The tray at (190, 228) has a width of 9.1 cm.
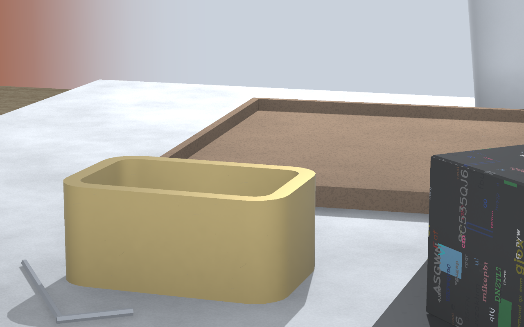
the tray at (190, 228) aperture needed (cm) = 9.1
